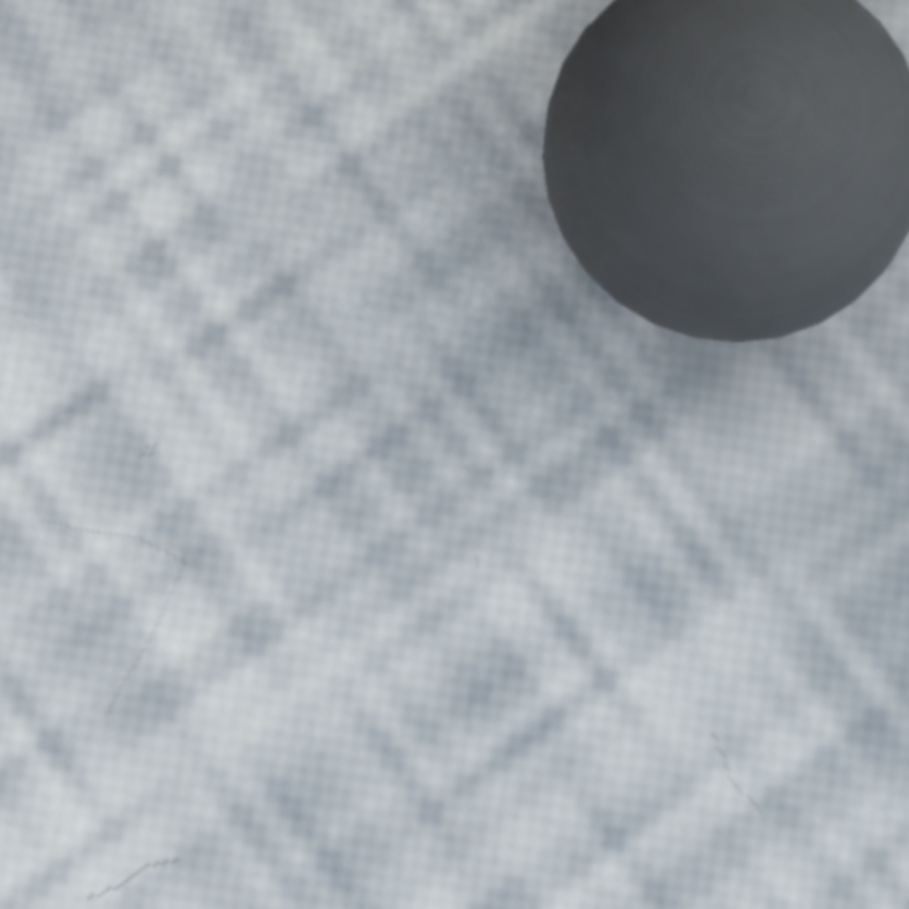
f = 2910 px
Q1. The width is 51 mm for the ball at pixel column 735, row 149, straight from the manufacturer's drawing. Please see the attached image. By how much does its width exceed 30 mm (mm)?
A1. That comes to 21 mm.

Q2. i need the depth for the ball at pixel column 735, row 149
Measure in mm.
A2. It's 371 mm away.

